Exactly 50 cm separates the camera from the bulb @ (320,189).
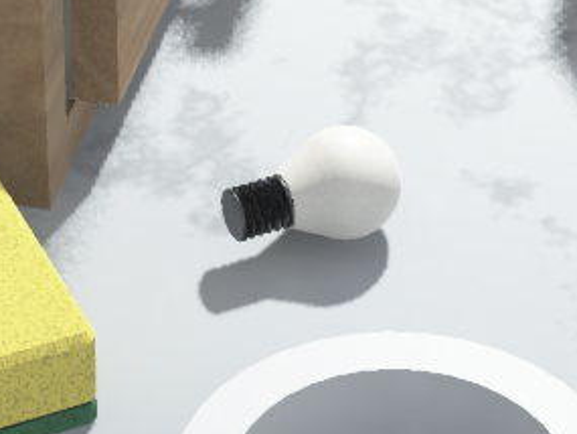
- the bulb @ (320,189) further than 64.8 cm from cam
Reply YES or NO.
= NO.
